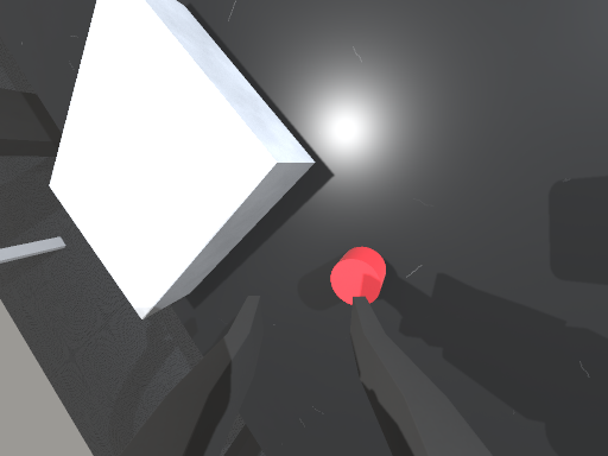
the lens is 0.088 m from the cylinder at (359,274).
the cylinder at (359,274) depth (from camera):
0.088 m
